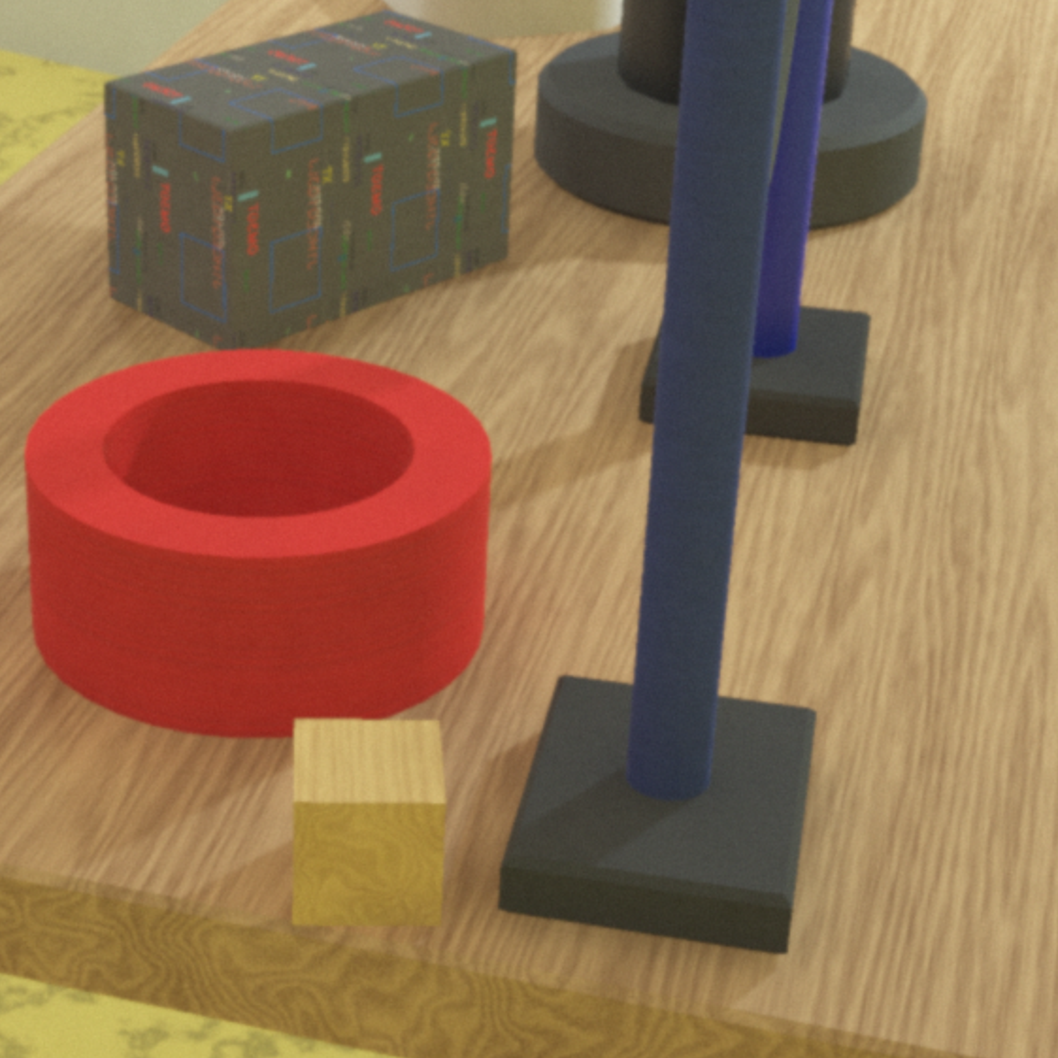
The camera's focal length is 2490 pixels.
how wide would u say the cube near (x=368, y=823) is 0.03 meters
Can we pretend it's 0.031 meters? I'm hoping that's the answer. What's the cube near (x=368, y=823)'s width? 0.03 meters
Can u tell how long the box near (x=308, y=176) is 0.139 meters
